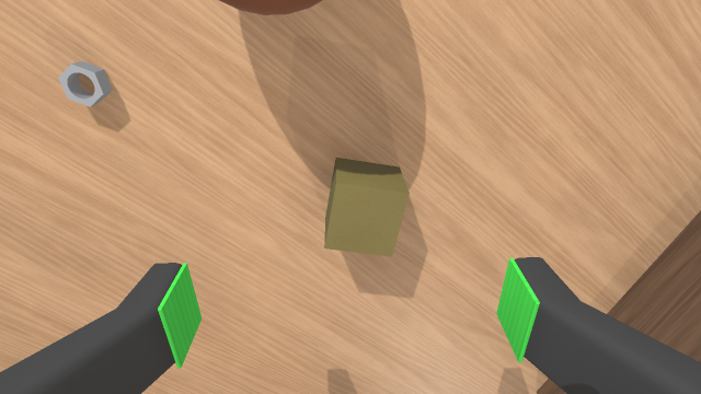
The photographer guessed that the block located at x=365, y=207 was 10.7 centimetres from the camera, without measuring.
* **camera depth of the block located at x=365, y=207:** 14.3 centimetres
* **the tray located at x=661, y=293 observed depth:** 18.2 centimetres
